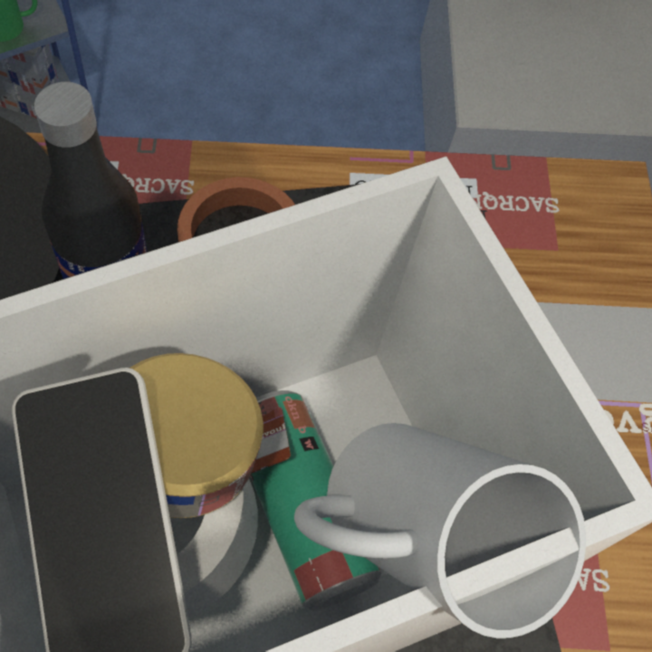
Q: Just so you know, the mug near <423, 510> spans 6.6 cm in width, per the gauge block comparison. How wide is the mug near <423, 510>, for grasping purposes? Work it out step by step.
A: Physical size ≈ 6.6 cm (as stated)
No estimate is needed, so the answer is 6.6 cm.
